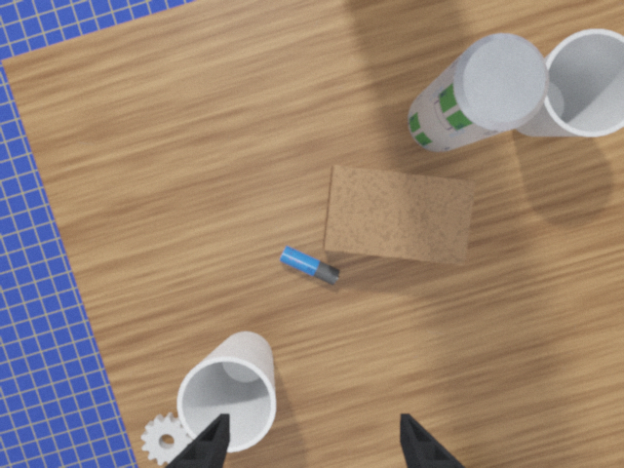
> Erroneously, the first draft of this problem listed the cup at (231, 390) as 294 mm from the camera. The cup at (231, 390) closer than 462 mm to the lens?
yes
